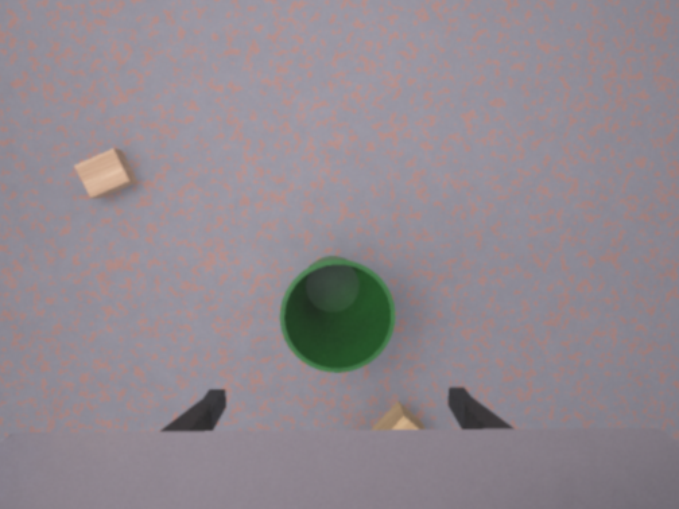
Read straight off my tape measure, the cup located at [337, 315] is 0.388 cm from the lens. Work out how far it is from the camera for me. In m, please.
That 0.388 cm doesn't fit this picture. I'd estimate 0.388 m.
